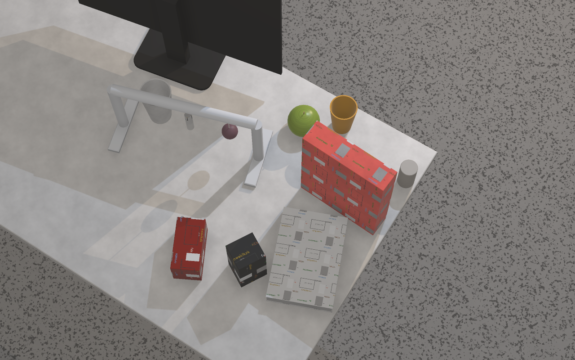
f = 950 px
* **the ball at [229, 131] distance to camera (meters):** 2.28
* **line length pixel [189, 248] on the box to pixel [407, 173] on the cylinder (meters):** 0.55
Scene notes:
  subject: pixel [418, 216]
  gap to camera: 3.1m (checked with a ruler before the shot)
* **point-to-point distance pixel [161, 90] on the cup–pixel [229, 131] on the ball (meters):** 0.2
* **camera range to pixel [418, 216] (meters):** 3.1
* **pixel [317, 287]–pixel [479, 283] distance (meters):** 0.95
